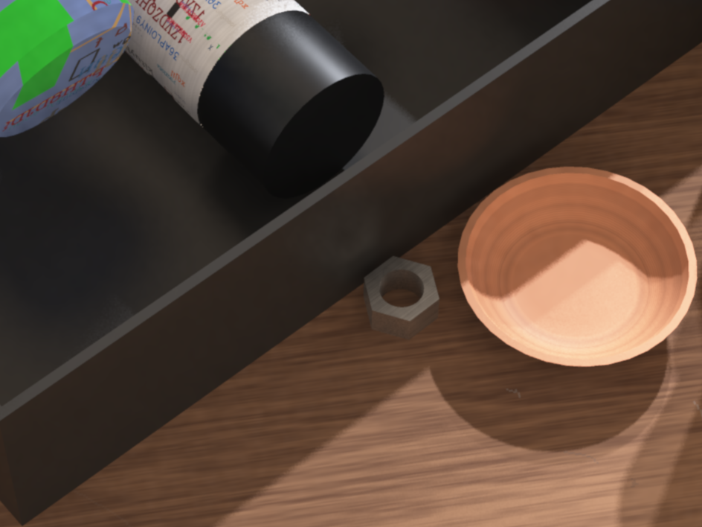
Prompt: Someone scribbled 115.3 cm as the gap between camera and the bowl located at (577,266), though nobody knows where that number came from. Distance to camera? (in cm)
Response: About 93.9 cm

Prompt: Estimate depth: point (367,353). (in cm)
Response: About 92.2 cm

